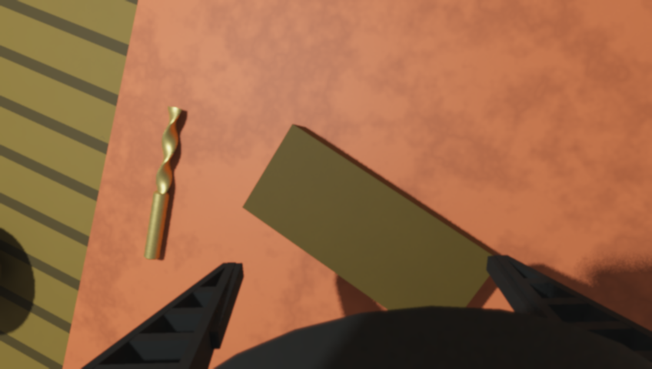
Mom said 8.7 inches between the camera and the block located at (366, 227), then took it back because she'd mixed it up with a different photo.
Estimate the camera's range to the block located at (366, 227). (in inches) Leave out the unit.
6.3
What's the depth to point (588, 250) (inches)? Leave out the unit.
6.4
